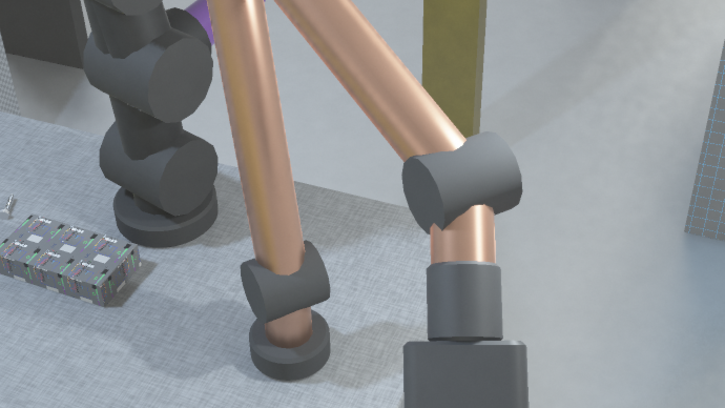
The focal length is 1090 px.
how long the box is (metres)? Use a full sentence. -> The true length of the box, not its pixel size, is 0.17 m.
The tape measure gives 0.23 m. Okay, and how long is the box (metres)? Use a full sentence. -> The longest visible dimension of the box is 0.23 m.
